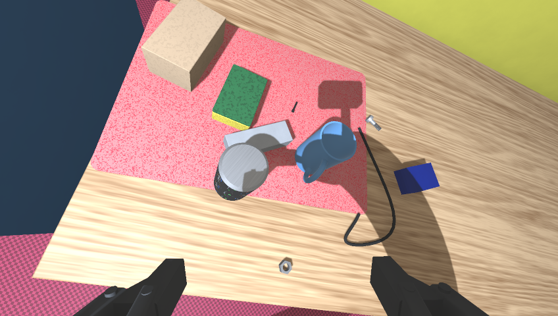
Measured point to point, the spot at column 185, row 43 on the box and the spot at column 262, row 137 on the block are 20 cm apart.
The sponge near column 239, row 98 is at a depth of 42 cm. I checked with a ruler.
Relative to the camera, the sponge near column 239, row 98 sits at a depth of 42 cm.
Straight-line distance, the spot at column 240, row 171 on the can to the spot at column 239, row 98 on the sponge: 19 cm.
